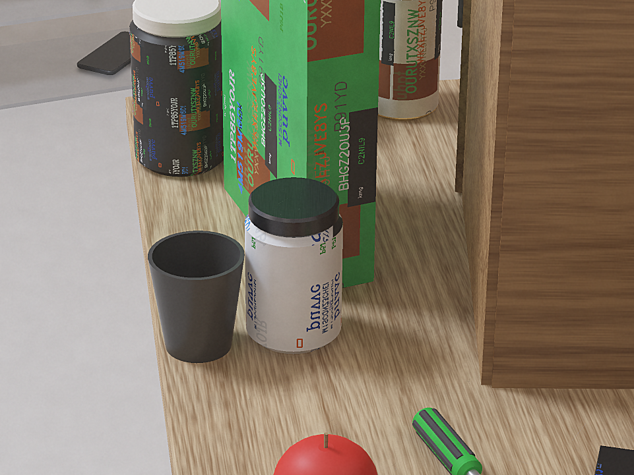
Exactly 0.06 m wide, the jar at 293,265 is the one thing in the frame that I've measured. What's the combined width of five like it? That would be 0.3 m.
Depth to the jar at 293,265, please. It's 1.23 m away.
